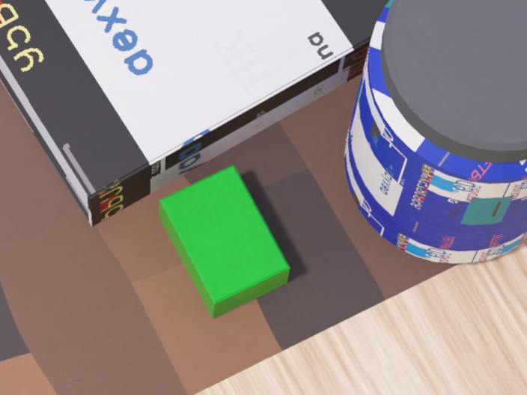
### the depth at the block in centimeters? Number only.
75.4

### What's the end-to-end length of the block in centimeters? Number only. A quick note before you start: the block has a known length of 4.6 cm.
4.6

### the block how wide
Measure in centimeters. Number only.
3.2

